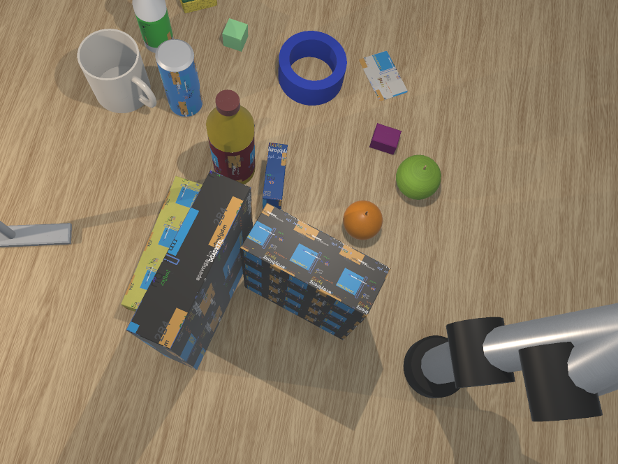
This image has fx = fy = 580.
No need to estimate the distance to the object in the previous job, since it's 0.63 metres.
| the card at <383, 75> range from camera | 0.987 metres |
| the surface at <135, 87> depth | 0.884 metres |
